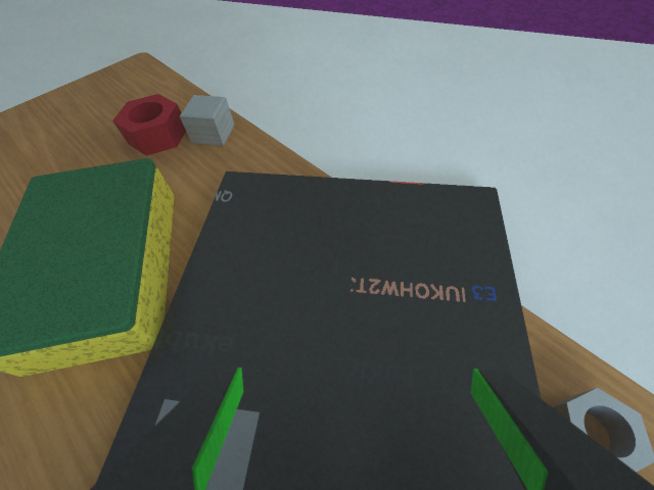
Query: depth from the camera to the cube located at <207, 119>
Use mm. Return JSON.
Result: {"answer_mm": 221}
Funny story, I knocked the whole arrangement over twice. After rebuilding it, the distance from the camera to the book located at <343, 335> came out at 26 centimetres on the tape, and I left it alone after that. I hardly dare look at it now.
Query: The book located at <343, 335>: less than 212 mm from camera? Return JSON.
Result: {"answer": false}
